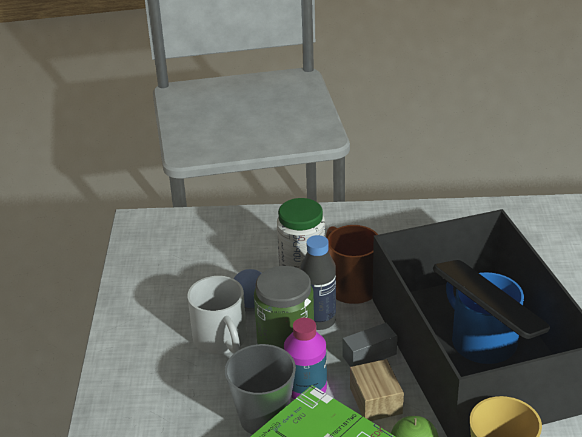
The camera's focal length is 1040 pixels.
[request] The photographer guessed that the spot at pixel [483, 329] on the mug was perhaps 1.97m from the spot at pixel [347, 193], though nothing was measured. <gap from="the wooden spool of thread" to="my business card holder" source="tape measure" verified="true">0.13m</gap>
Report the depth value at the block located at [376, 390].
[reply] approx. 1.33m
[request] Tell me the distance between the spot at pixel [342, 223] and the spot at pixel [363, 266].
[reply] approx. 0.21m
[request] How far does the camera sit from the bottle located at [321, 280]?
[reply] approx. 1.43m
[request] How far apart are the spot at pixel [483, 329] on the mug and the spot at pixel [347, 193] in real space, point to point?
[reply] approx. 1.69m
